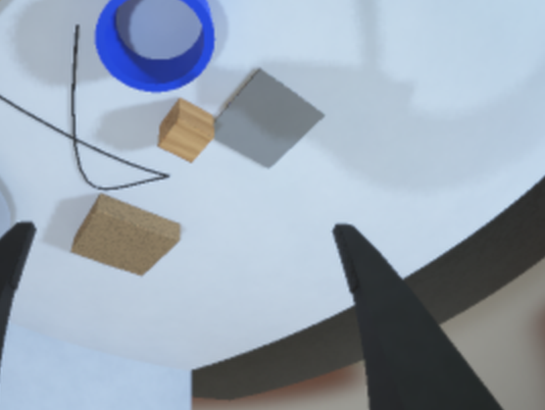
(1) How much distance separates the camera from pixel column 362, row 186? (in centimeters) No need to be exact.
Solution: About 47cm
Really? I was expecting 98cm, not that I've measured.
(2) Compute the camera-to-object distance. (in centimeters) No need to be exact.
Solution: About 47cm
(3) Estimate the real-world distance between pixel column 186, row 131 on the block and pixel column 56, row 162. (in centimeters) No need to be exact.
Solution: About 18cm
